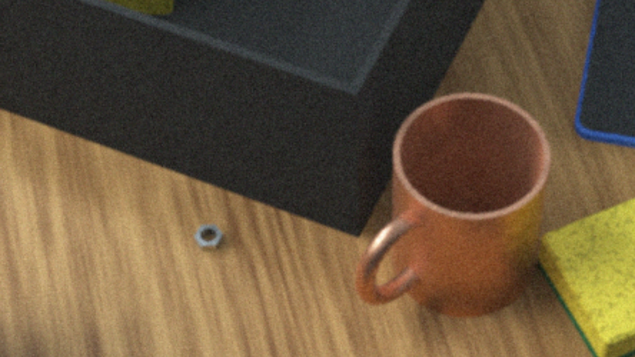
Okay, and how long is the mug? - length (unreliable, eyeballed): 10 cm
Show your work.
Depth ≈ 81.5 cm
Opposite edges: (439, 311), (471, 93)
Size in pixels = √((471 - 439)² + (311 - 93)²) = 220 px
Focal length ≈ 1620 px
True size = depth · size in pixels / focal length = 81.5 · 220 / 1620 = 11.1 cm
